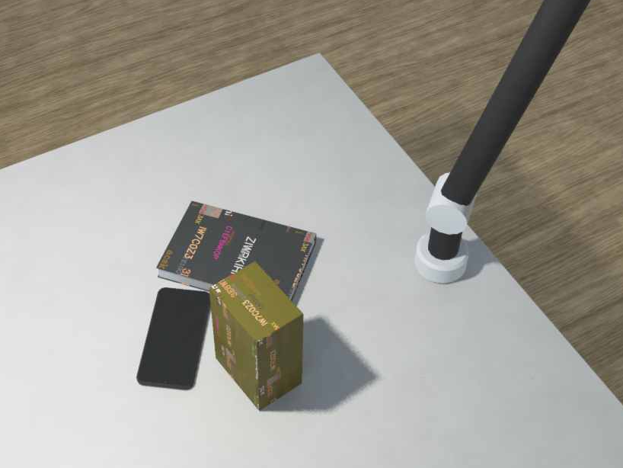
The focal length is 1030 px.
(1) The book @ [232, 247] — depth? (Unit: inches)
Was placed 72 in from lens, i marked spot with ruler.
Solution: 72
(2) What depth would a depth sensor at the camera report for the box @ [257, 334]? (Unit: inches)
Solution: 59
